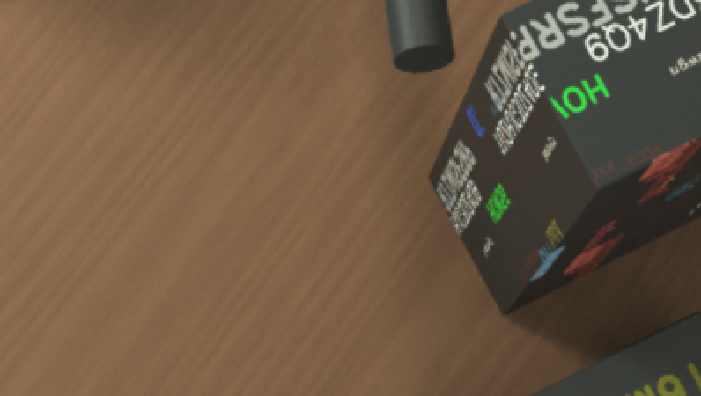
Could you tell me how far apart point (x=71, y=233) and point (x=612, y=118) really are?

approx 275 millimetres

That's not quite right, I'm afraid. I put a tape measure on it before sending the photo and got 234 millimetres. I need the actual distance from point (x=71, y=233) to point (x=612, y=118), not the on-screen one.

234 millimetres

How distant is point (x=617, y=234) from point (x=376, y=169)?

I get 101 millimetres.

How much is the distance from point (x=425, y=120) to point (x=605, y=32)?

186 millimetres

